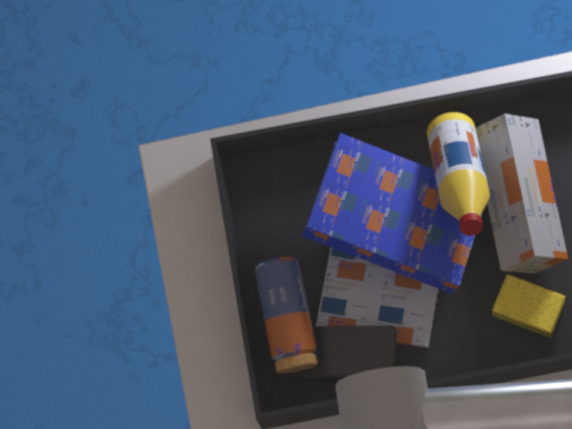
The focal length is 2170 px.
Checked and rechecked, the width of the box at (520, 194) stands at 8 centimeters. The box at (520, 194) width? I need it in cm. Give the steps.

Actual span = 8.0 cm (as stated)
So the width is 8.0 cm.
